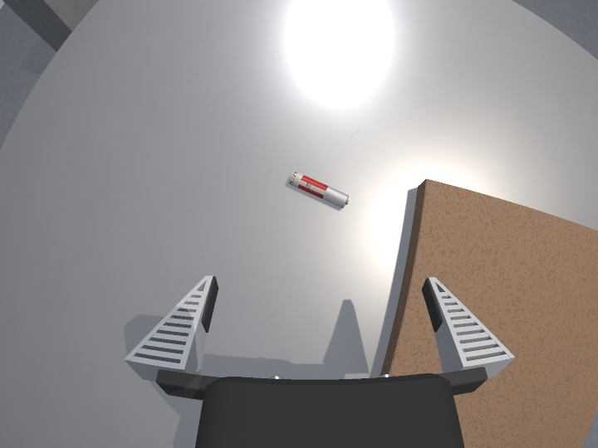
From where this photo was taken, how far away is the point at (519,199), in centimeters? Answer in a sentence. Seen from the camera, the point at (519,199) lies at a depth of 22 centimetres.
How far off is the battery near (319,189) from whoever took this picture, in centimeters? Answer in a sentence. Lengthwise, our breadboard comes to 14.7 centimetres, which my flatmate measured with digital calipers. Measured from the camera, the battery near (319,189) is 22 centimetres away.
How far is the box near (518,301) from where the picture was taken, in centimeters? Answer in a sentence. Along the camera's viewing axis, the box near (518,301) is 18.5 centimetres out.
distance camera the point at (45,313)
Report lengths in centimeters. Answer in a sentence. In camera coordinates, the point at (45,313) has a depth of 22.8 centimetres.
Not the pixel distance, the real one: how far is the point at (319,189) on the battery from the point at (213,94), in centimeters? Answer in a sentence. The point at (319,189) on the battery and the point at (213,94) are 13.1 centimetres apart.
